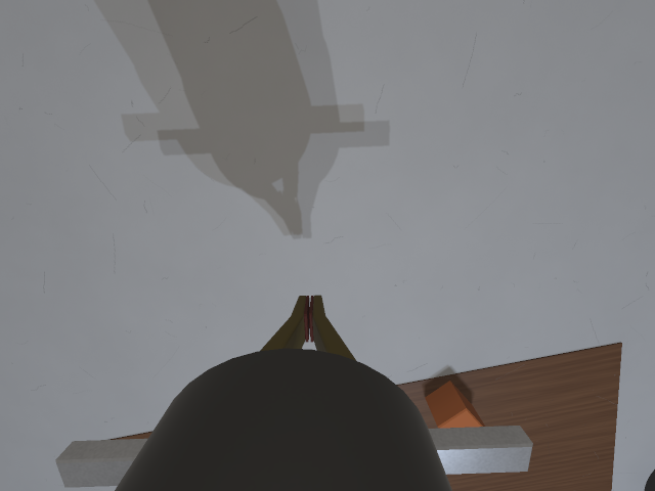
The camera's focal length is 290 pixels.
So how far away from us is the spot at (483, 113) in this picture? around 0.177 m
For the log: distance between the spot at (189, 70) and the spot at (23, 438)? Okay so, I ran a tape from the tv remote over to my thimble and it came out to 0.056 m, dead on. around 0.315 m
